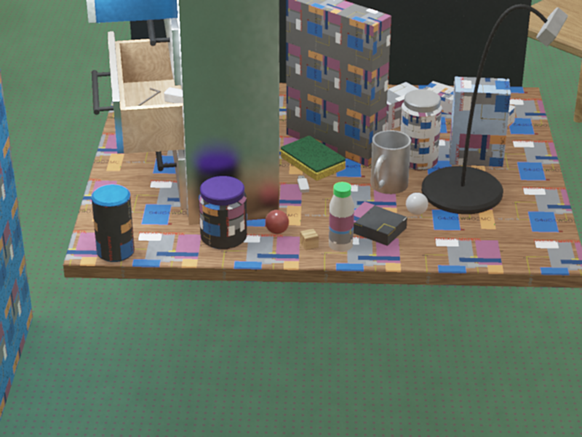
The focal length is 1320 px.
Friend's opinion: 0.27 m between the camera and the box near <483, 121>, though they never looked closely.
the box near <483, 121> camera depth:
2.49 m
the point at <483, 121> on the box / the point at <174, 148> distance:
0.6 m
